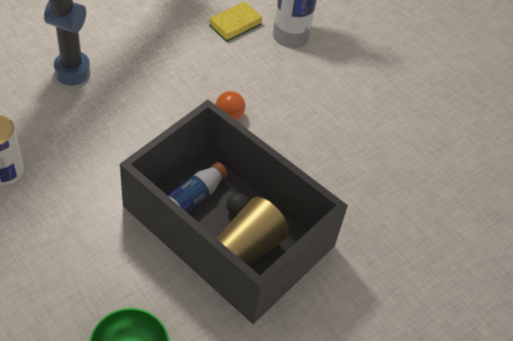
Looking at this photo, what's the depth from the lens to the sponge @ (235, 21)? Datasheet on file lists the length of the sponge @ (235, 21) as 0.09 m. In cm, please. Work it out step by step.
Real span ≈ 9.0 cm, as given
Edges: (215, 31), (256, 11)
Apparent span = √((256 - 215)² + (31 - 11)²) = 46 px
Focal length ≈ 770 px
Depth = focal length × real span / apparent span = 770 × 9.0 / 46 = 150.7 cm
